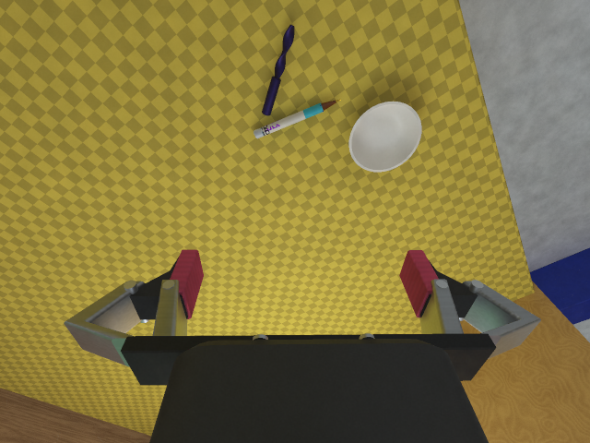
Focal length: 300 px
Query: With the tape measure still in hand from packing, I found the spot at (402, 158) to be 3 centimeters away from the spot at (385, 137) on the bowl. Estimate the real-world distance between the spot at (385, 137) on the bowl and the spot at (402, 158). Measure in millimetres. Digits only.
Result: 30
